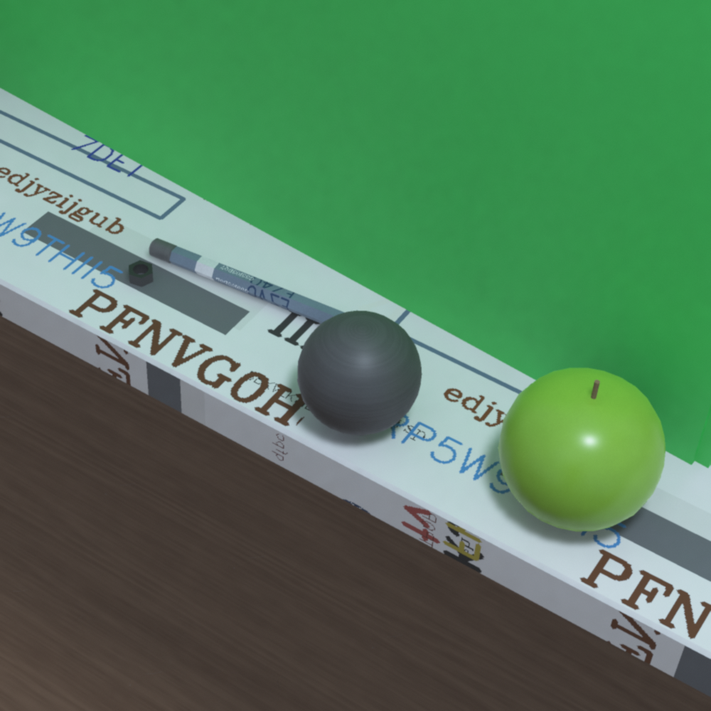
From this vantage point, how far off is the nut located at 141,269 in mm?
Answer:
approx. 836mm
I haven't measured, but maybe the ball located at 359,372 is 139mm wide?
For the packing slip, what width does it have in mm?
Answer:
approx. 60mm
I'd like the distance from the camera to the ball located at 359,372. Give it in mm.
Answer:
approx. 720mm
